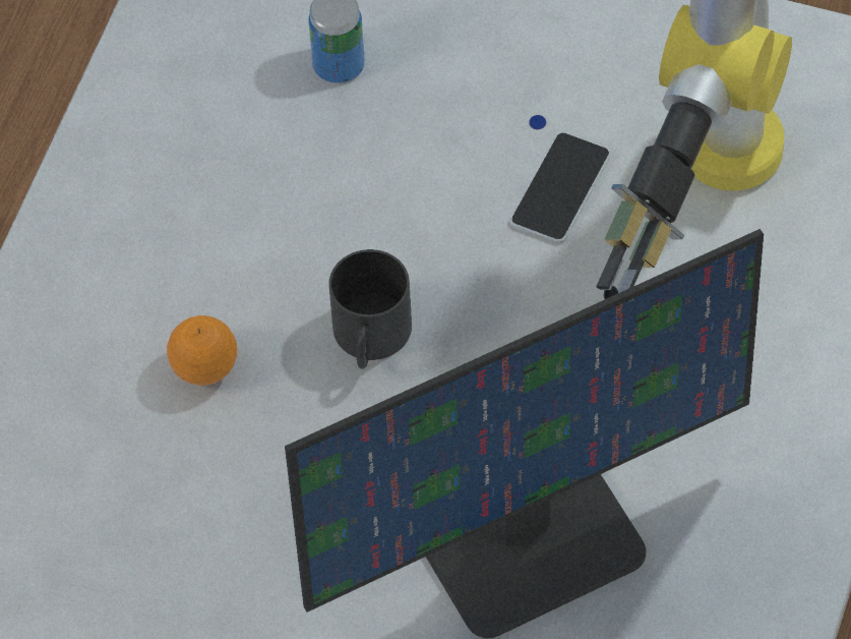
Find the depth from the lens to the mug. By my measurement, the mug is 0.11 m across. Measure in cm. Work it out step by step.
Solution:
Real size = 11.0 cm (from the question)
Edge pixels: (332, 312), (410, 305)
Apparent size = √((410 − 332)² + (312 − 305)²) = 78 px
Focal length ≈ 3700 px
Distance from the camera = focal length × real size ÷ apparent size = 3700 × 11.0 ÷ 78 = 521.8 cm
